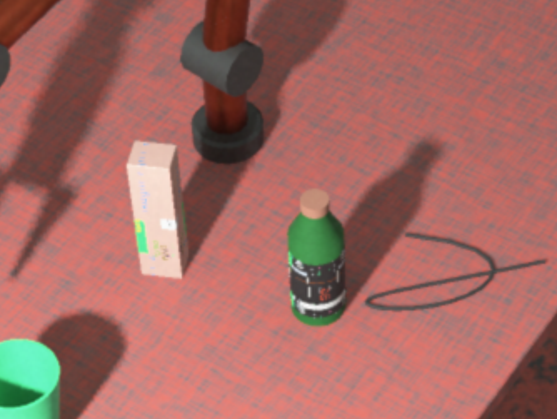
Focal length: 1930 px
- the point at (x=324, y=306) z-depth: 7 ft.
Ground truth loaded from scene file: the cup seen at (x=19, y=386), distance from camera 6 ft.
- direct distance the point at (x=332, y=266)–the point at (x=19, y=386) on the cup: 1 ft.
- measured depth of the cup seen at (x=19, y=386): 6 ft.
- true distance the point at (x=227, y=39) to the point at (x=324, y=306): 1 ft.
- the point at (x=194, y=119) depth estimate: 7 ft.
